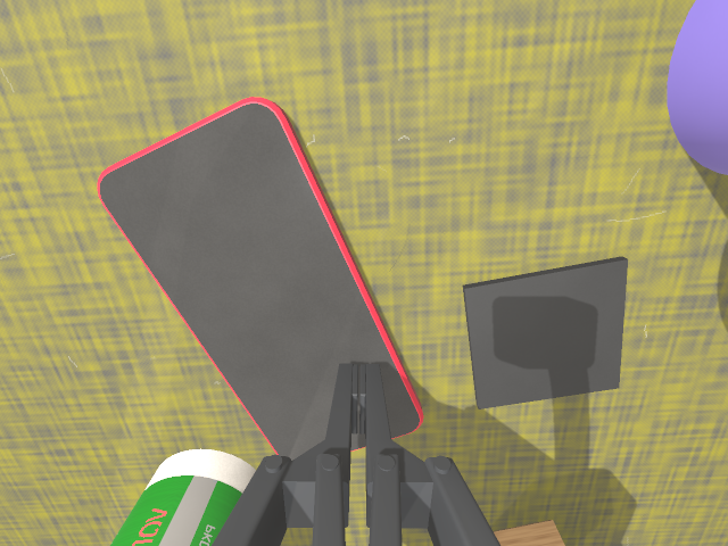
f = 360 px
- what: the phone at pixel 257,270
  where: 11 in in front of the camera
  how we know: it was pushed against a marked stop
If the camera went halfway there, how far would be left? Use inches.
5.5 in
